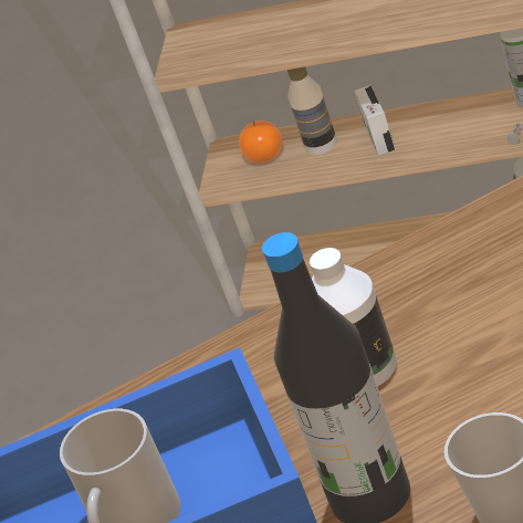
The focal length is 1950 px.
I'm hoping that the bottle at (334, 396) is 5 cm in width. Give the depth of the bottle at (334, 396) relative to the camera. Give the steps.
Actual size ≈ 7.5 cm
Opposite edges: (286, 392), (370, 363)
Size in the image = √((370 − 286)² + (392 − 363)²) = 89 px
Distance = focal length × actual size / size in the image = 1950 × 7.5 / 89 = 164.3 cm
